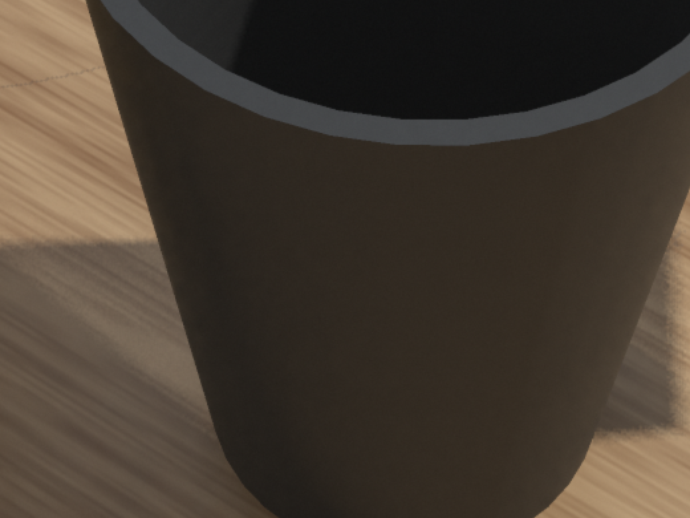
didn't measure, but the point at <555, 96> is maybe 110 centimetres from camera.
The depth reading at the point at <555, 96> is 29 centimetres.
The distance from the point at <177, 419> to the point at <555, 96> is 6 centimetres.
